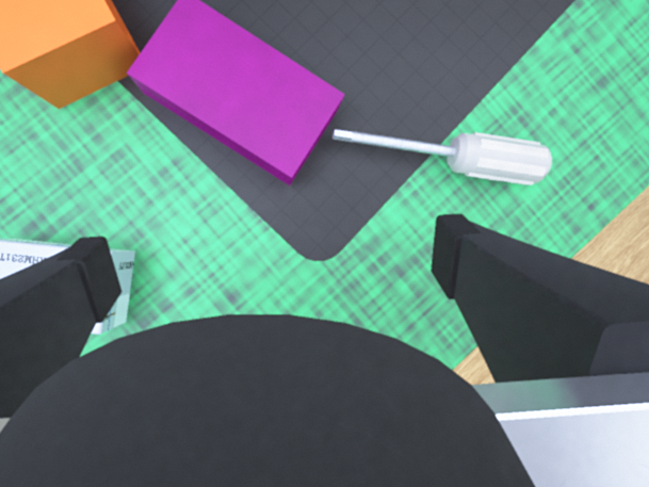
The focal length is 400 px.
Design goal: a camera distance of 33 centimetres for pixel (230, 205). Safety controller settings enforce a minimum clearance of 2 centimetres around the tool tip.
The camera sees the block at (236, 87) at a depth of 19.6 centimetres.
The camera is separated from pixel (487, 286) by 8.9 centimetres.
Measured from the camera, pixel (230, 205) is 22.2 centimetres away.
